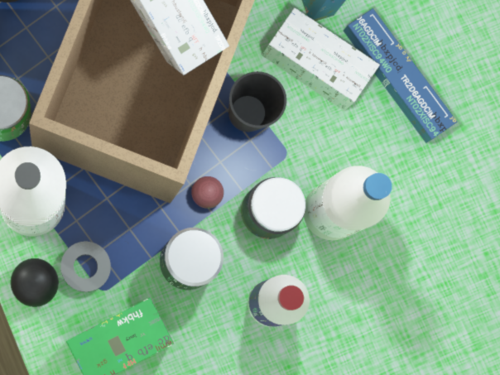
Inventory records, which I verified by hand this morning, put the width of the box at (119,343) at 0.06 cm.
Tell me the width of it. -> Roughly 0.06 meters. The 0.06 cm figure must have the wrong number or unit.
